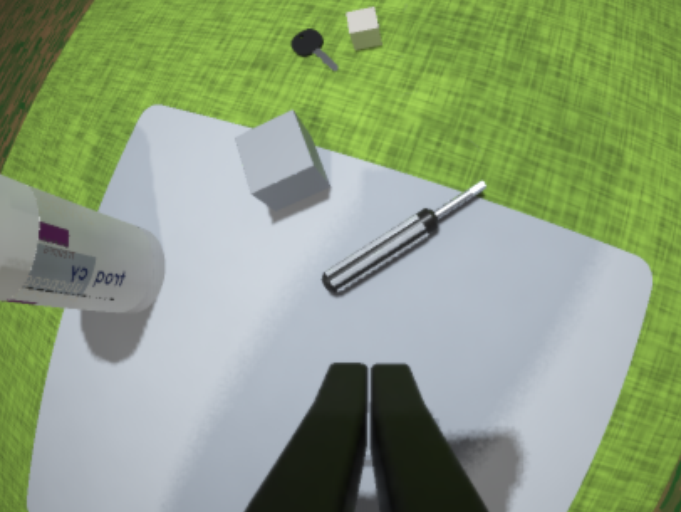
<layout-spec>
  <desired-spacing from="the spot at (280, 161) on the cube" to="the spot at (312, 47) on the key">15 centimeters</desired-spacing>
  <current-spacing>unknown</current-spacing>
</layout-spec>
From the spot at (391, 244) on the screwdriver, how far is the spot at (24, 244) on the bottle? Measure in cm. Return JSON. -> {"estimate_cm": 20.2}
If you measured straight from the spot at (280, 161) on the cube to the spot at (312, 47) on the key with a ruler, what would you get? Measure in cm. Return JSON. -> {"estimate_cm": 11.8}
